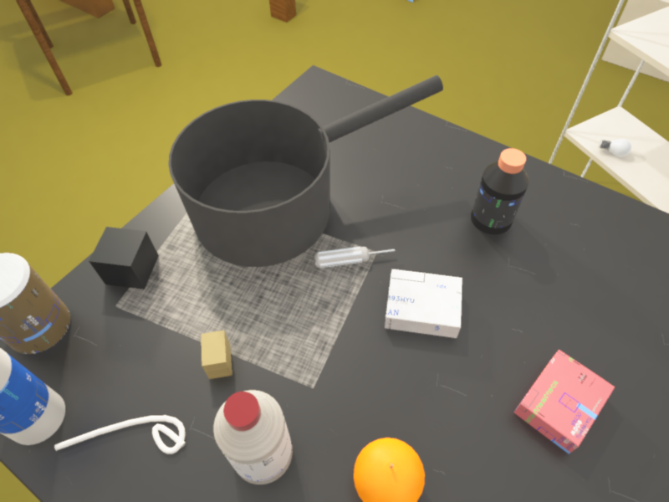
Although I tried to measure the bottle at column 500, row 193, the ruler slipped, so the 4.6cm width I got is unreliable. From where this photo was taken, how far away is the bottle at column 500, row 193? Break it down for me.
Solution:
True span ≈ 5.6 cm
Edge pixels: (480, 182), (522, 199)
Span in pixels = √((522 - 480)² + (199 - 182)²) = 45 px
Focal length ≈ 520 px
Depth = focal length · true span / span in pixels = 520 · 5.6 / 45 = 64.7 cm
